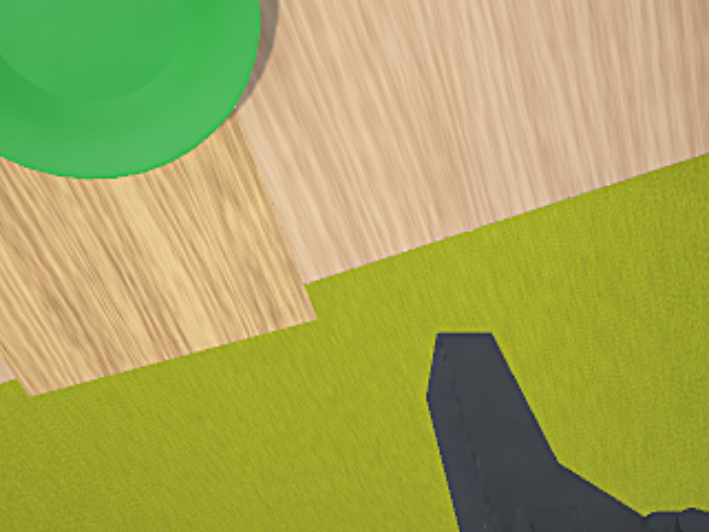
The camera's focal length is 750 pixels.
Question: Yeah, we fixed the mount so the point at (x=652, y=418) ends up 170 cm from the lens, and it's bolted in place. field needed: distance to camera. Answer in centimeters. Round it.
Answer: 170 cm.

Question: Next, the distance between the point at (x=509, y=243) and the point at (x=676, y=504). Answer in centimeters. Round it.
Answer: 89 cm.

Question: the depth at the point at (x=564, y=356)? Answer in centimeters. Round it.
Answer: 157 cm.

